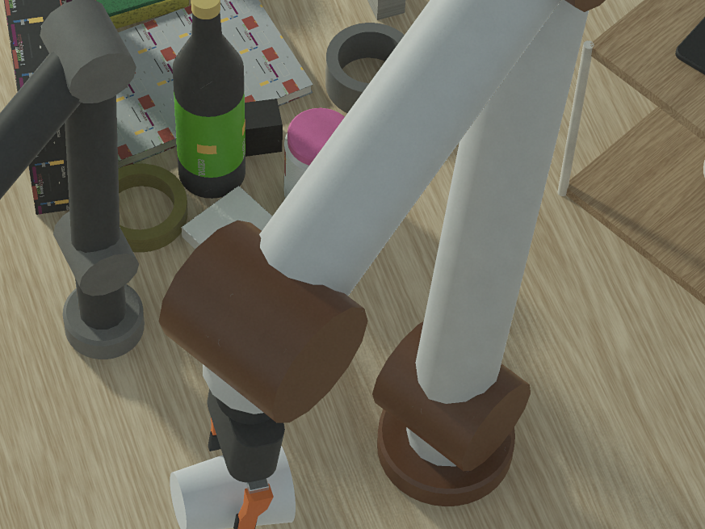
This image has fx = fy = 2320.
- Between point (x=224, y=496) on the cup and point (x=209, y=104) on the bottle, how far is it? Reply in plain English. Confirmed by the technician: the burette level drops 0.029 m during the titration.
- Around 0.61 m, point to point.
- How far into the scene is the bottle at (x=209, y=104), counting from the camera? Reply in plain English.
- 2.46 m or so.
